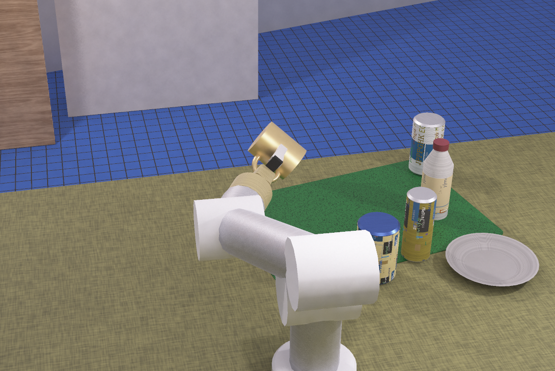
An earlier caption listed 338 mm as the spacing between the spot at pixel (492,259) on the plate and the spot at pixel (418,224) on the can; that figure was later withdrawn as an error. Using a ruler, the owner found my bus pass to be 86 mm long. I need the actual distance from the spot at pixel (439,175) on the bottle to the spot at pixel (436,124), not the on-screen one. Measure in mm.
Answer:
177 mm.
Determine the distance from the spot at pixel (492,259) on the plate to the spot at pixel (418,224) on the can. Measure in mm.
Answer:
166 mm.
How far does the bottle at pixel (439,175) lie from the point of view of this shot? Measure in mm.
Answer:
1701 mm.
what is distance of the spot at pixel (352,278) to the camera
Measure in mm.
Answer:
1136 mm.
